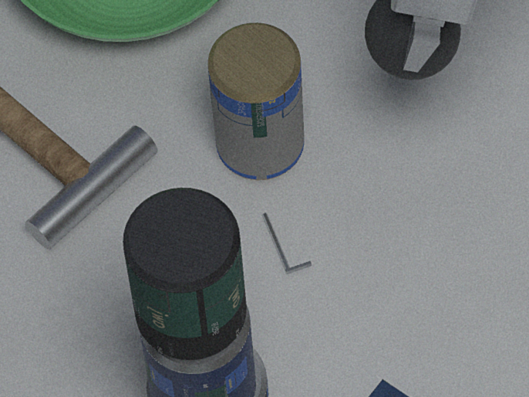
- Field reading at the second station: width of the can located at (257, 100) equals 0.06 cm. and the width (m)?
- 0.06 cm can't be right. It looks like about 0.06 metres.
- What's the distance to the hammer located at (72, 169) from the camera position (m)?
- Roughly 2.02 metres.
